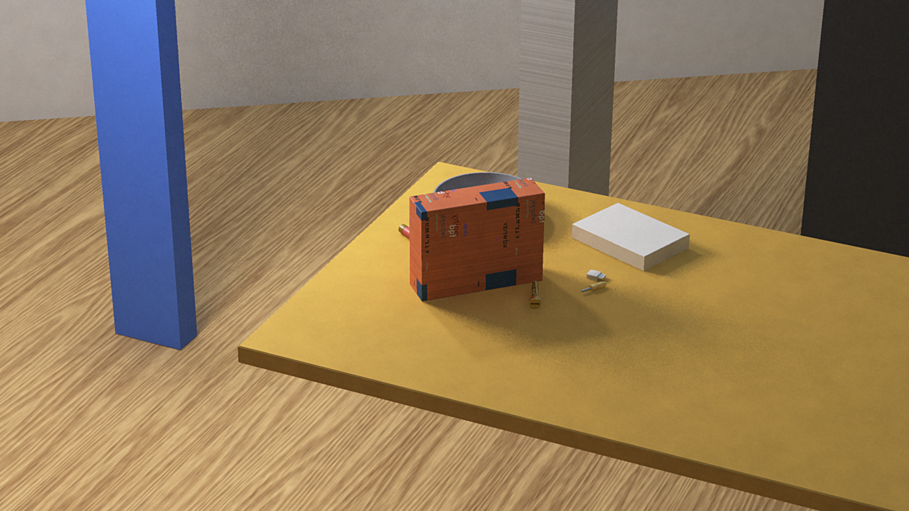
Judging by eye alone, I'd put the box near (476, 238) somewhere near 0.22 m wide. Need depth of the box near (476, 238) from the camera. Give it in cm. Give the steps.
Physical span ≈ 21.1 cm
Edges: (410, 249), (543, 229)
Span in pixels = √((543 - 410)² + (249 - 229)²) = 134 px
Focal length ≈ 1950 px
Distance from the camera = focal length · physical span / span in pixels = 1950 · 21.1 / 134 = 307.1 cm
